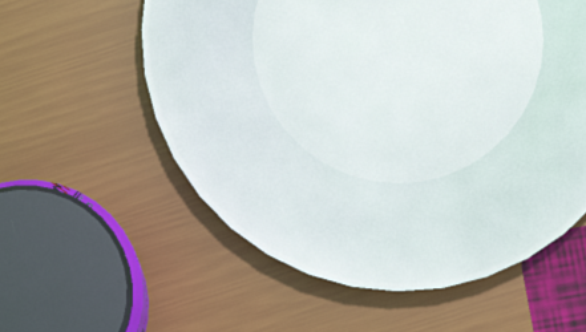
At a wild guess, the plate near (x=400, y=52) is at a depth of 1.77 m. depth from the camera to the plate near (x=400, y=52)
It's roughly 1.34 m from the lens.
